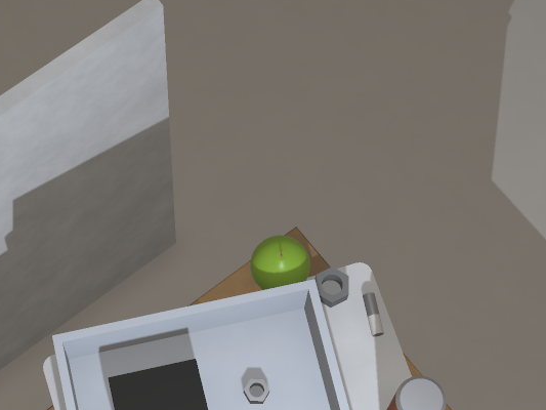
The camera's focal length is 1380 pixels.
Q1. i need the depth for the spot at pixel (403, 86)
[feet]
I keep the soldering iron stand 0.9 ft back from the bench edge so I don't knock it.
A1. 8.1 ft

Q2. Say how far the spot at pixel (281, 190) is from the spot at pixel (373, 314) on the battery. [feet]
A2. 2.6 ft

